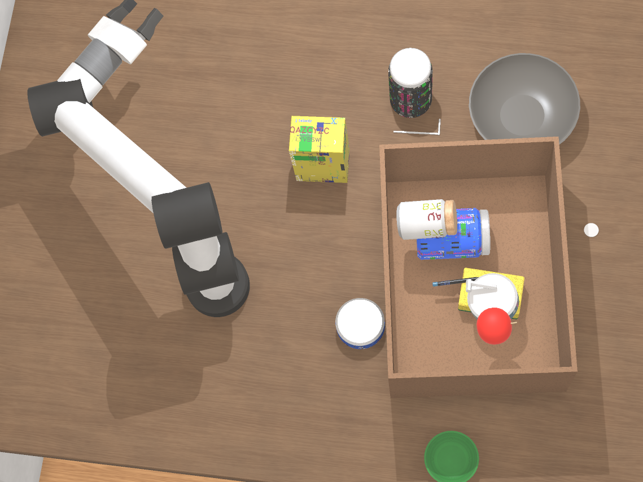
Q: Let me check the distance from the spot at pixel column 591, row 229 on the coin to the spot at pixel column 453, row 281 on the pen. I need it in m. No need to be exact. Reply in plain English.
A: Roughly 0.3 m.
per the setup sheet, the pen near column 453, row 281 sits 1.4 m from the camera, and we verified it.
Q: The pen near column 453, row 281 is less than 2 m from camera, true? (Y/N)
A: Y
